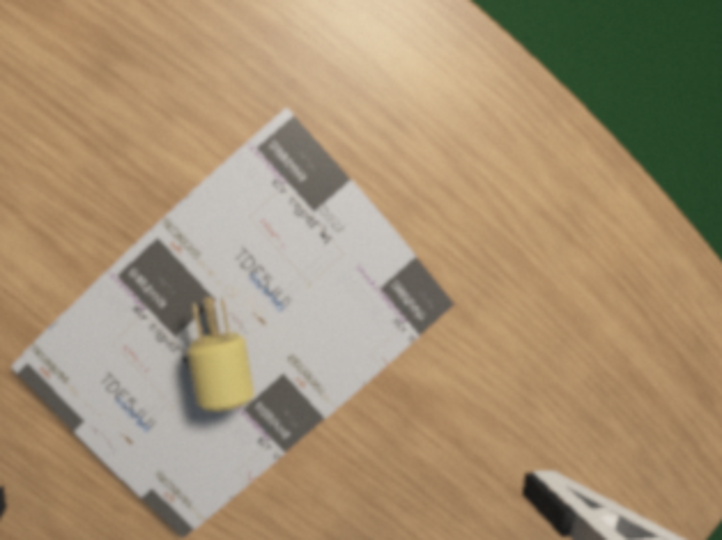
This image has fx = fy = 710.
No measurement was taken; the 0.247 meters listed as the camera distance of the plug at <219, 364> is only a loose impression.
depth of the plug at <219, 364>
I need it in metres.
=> Somewhere near 0.307 meters.
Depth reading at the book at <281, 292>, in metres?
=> The camera is 0.344 meters from the book at <281, 292>.
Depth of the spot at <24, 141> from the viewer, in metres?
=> I'd estimate 0.322 meters.
